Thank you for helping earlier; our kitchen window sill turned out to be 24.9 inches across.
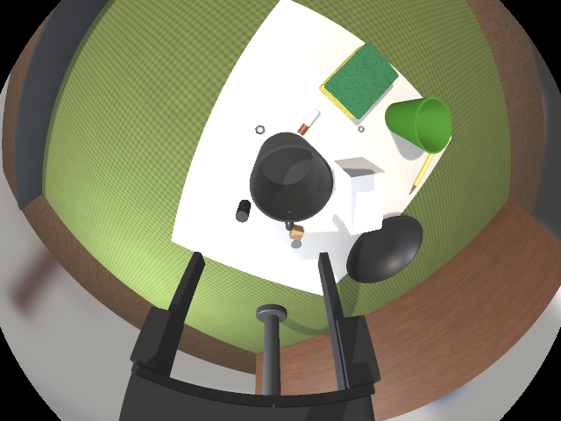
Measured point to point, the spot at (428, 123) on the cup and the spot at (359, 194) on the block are 6.7 inches apart.
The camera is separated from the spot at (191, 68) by 8.1 inches.
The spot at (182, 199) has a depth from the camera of 12.3 inches.
